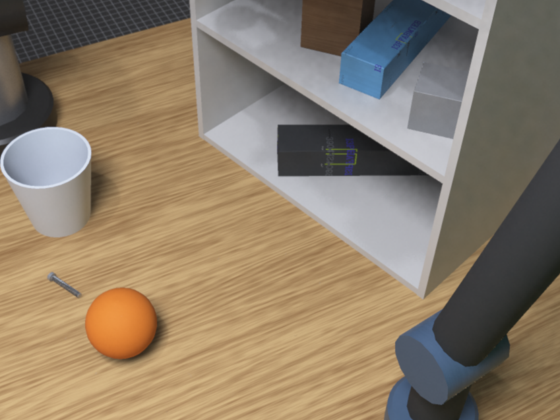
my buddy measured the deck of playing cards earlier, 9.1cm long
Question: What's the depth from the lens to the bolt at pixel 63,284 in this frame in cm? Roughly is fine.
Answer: 84cm.

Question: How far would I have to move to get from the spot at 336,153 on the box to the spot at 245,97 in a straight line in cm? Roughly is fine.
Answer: 16cm.

